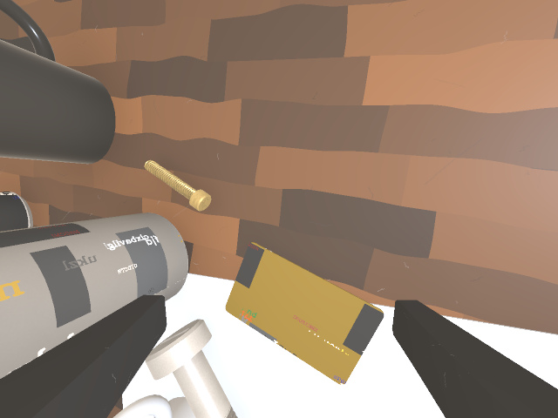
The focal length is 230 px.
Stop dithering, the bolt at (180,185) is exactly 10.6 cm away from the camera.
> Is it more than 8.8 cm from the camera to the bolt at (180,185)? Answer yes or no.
yes
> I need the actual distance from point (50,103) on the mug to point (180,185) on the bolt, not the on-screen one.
I get 6.4 cm.
